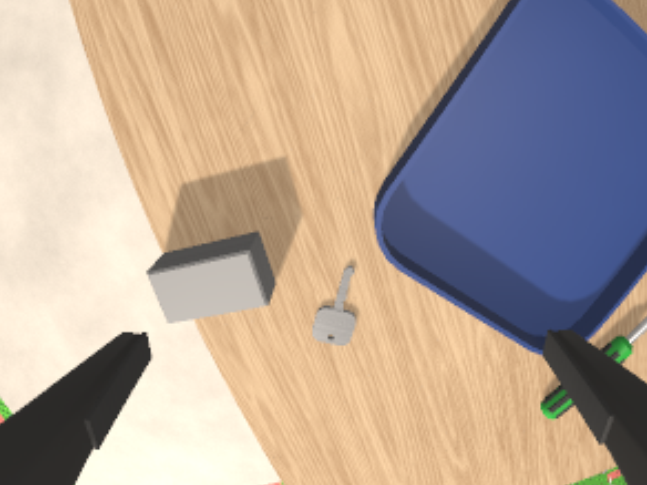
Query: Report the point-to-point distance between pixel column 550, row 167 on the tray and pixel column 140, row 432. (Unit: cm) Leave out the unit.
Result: 34.1
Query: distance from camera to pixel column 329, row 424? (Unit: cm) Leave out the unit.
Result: 32.4
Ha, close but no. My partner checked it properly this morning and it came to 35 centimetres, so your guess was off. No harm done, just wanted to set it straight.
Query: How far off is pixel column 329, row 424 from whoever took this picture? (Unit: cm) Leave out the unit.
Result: 35
